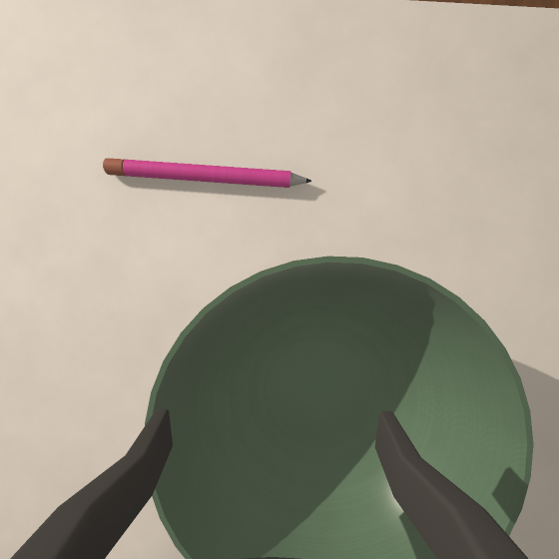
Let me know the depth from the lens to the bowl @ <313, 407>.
Roughly 21.8 cm.
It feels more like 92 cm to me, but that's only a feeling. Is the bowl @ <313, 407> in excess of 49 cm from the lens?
No.
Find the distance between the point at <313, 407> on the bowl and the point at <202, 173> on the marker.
Roughly 18.6 cm.
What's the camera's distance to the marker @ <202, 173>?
Roughly 20.4 cm.
